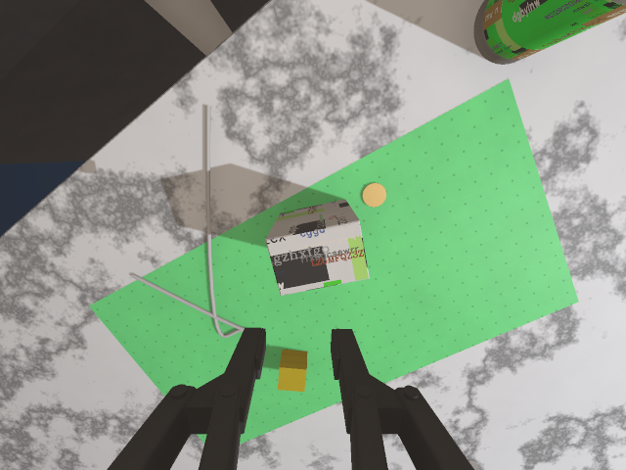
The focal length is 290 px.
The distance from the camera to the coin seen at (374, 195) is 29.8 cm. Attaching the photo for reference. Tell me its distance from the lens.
29.8 cm
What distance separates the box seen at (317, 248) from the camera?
Around 21.3 cm
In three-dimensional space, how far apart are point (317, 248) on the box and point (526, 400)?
Around 37.9 cm
